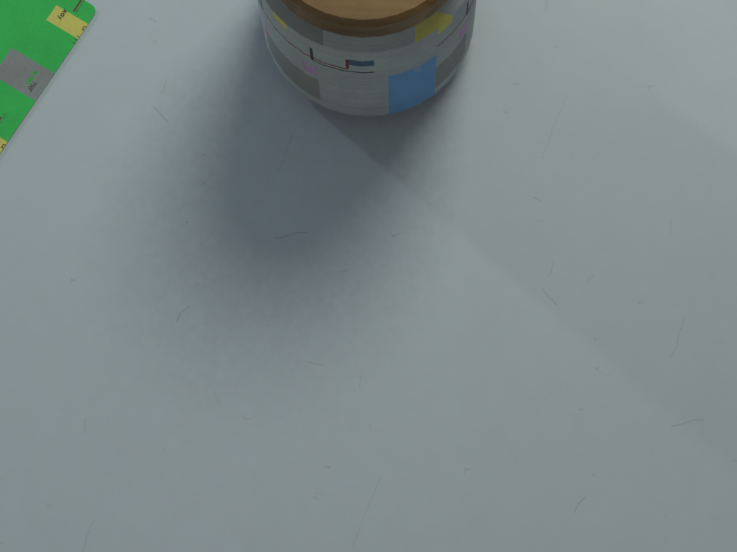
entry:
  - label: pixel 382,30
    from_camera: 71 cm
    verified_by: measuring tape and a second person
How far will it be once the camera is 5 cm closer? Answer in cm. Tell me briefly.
Going by the figure you gave, it's 66 cm.
